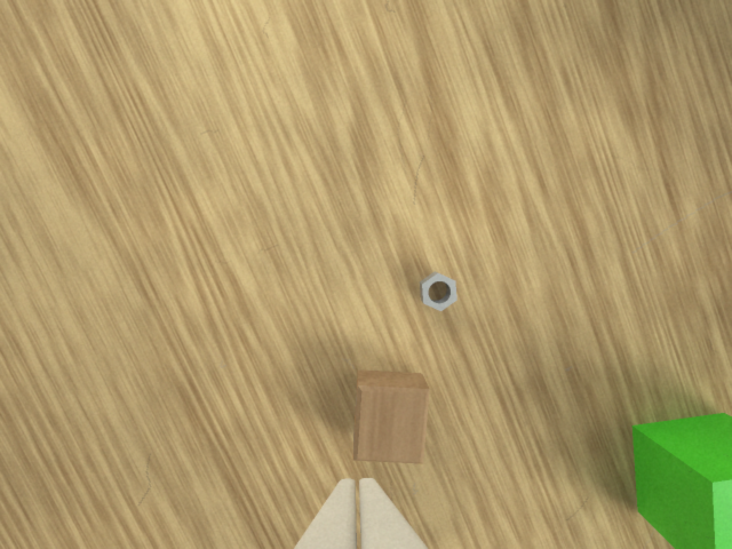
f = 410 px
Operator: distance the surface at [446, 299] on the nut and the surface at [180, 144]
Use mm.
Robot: 117 mm
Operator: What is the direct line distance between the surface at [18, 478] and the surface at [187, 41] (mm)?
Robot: 185 mm
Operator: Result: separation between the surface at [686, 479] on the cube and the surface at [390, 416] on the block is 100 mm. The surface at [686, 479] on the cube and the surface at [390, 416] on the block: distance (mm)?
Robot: 100 mm
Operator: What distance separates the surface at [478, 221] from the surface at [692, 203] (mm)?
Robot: 80 mm
